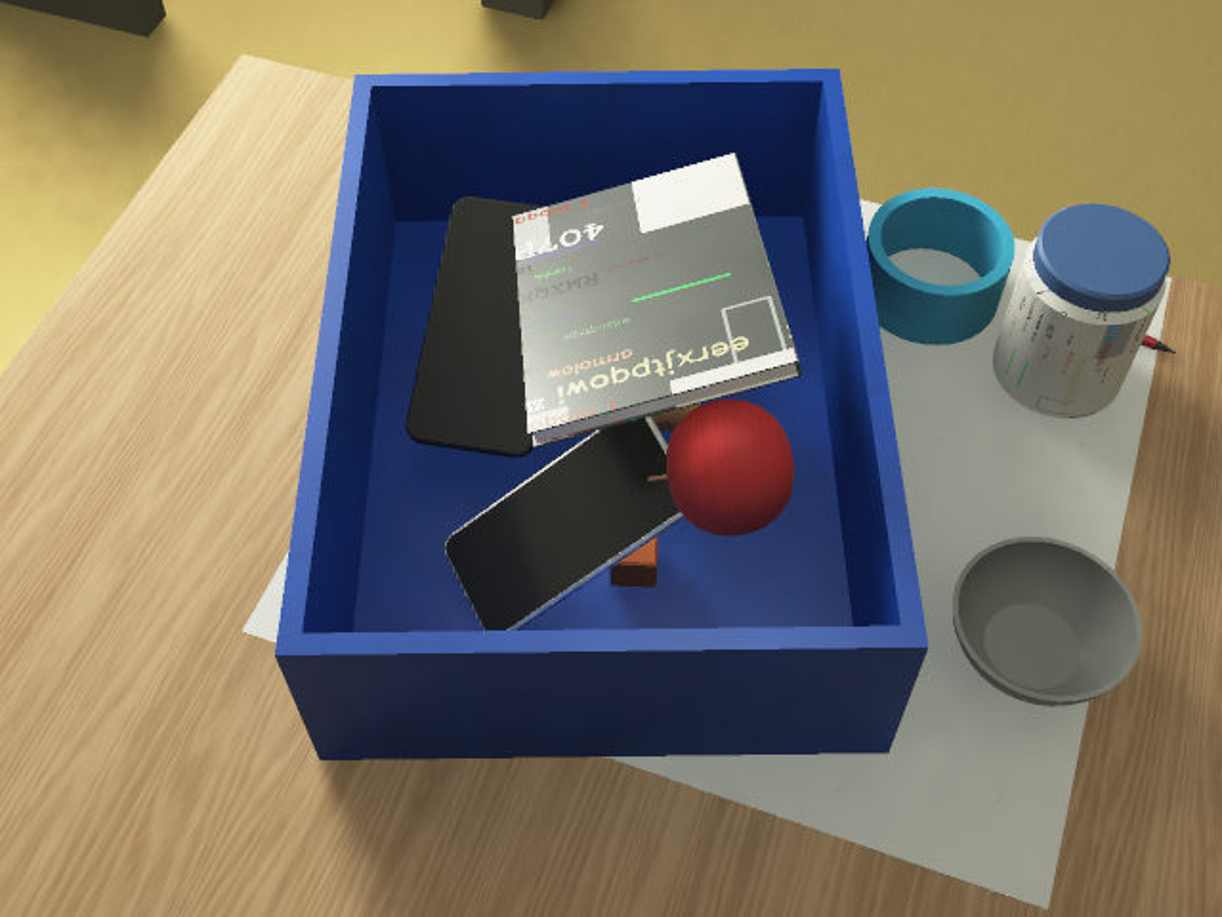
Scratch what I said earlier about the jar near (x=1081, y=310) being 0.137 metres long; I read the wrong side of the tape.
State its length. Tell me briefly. Somewhere around 0.129 metres.
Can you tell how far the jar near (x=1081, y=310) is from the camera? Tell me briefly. Close to 0.802 metres.
